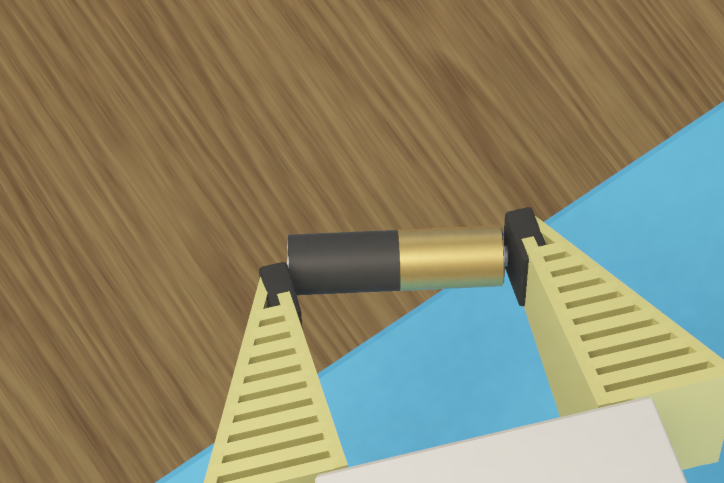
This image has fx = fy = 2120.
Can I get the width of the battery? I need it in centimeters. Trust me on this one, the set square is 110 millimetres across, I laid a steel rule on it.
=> about 1.4 centimetres
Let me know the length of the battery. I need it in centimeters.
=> about 5.1 centimetres
